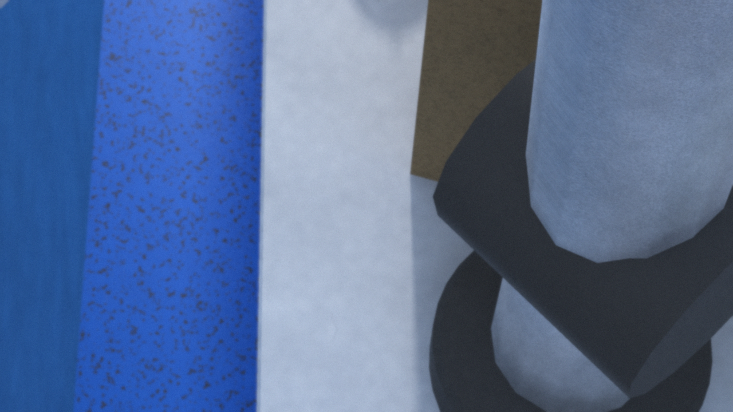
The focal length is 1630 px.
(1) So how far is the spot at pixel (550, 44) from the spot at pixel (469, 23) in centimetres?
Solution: They're about 21.8 cm apart.
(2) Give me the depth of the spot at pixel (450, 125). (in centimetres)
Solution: 84.2 cm, roughly.
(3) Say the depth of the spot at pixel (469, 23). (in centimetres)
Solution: About 76 cm.
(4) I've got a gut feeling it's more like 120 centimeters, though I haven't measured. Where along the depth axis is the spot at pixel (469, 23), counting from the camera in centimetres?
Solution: About 76 cm from the camera.
